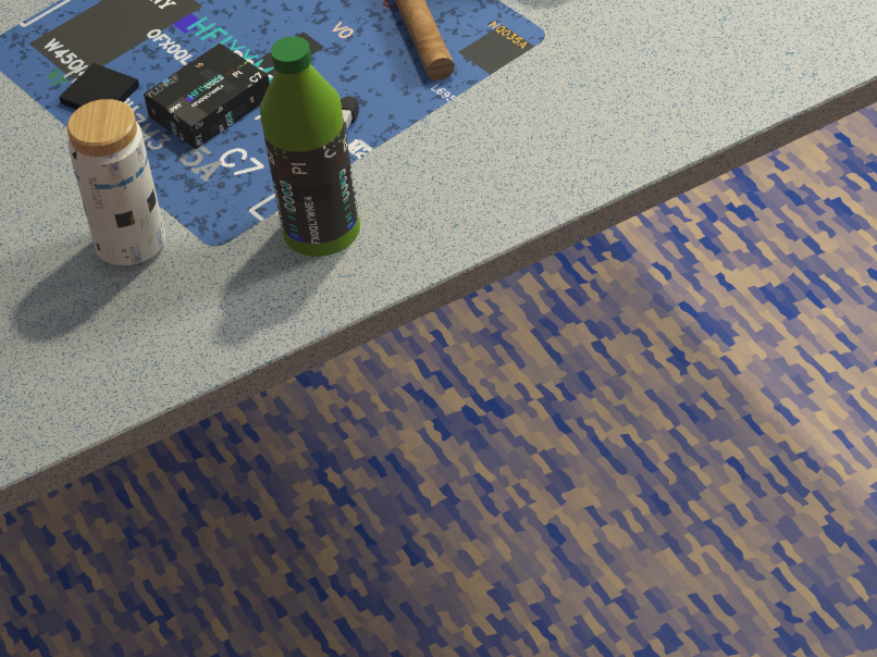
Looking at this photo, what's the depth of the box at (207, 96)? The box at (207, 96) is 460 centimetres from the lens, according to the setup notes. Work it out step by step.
Distance from the camera = 460.0 cm (from the question)
So the depth is 460.0 cm.
